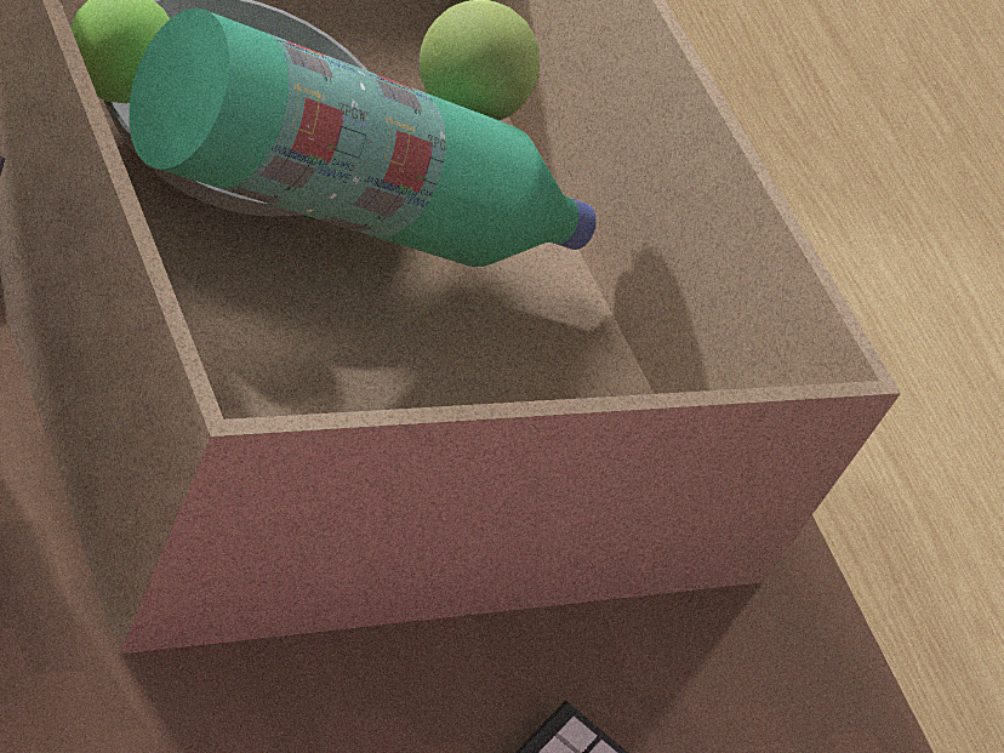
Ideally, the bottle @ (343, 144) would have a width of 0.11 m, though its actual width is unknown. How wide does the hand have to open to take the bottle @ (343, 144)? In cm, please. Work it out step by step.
Depth ≈ 128.1 cm
Edges: (338, 224), (391, 80)
Apparent size = sqrt((391 - 338)^2 + (224 - 80)^2) = 153 px
Focal length ≈ 2290 px
True size = depth * apparent size / focal length = 128.1 * 153 / 2290 = 8.6 cm
